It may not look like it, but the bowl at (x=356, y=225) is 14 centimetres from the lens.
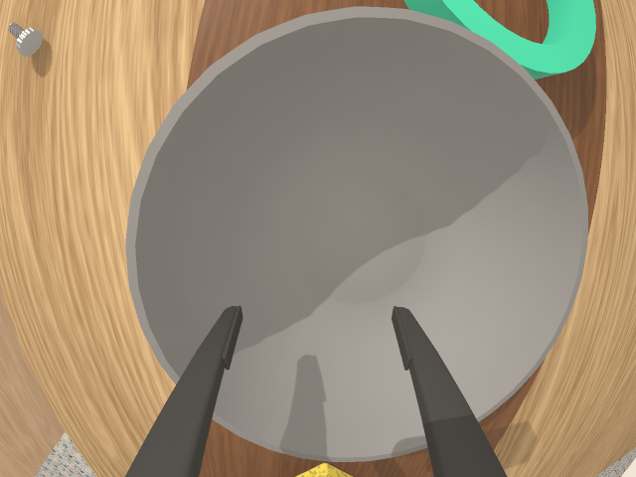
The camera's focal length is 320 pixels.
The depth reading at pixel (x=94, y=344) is 15.5 centimetres.
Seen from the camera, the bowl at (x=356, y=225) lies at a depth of 14 centimetres.
